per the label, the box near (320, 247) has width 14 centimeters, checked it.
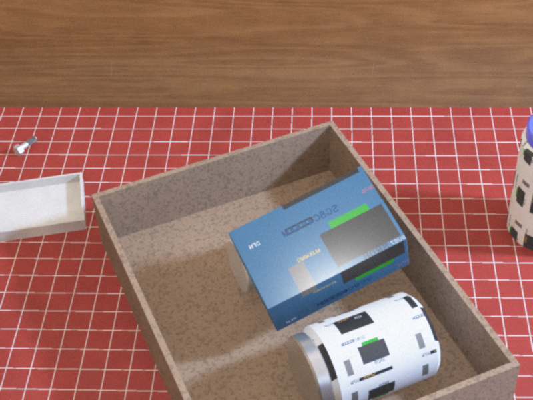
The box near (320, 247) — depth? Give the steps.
True size = 14.0 cm (as stated)
Edge pixels: (252, 282), (389, 212)
Size in the image = √((389 - 252)² + (282 - 212)²) = 154 px
Focal length ≈ 1030 px
Distance from the camera = focal length · true size / size in the image = 1030 · 14.0 / 154 = 93.6 cm
